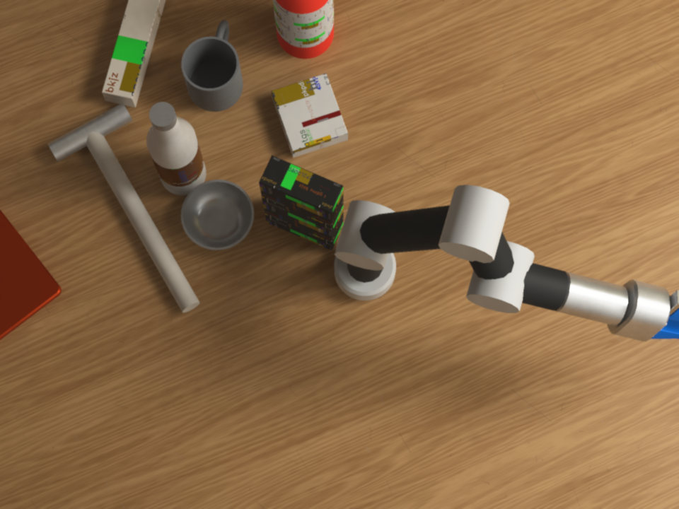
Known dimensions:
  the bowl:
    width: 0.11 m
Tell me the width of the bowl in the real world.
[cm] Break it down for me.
True size ≈ 11.0 cm (your figure)
There's nothing to calculate: the width is 11.0 cm.
